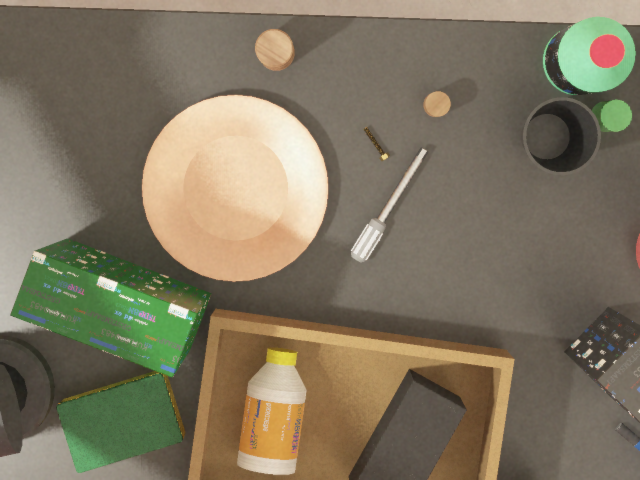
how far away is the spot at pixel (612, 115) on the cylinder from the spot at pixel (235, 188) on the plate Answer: roughly 0.4 m
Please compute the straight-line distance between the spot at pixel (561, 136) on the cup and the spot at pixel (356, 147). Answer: roughly 0.2 m
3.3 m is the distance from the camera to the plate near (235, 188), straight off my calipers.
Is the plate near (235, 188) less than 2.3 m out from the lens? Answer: nope
